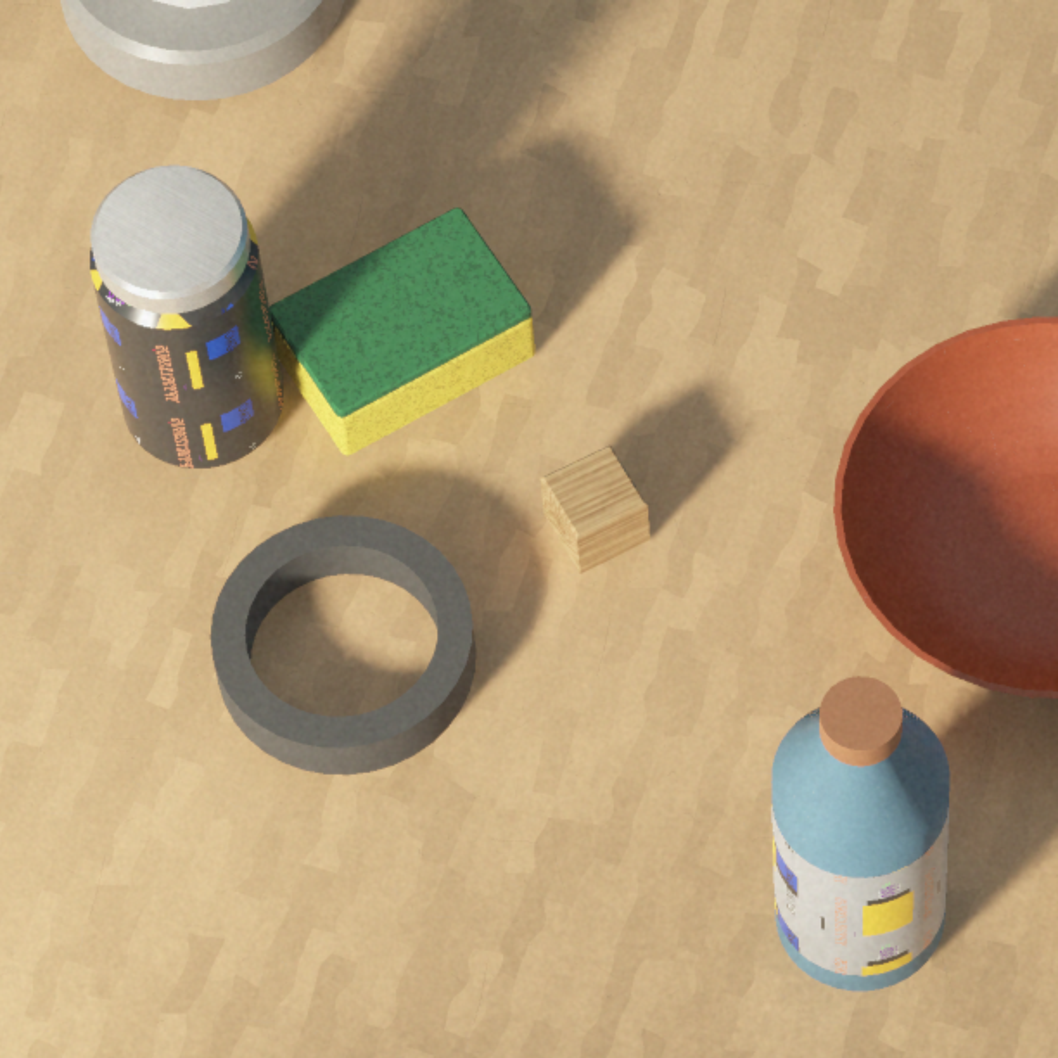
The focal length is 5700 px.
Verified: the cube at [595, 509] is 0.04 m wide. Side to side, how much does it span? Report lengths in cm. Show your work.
Physical size ~ 4.0 cm (your figure)
No estimate is needed, so the answer is 4.0 cm.
